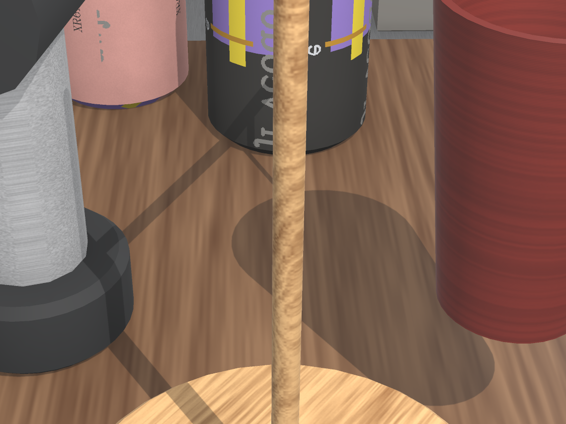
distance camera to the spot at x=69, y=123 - 16.5 in
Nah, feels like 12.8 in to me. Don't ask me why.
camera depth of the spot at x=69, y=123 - 16.5 in
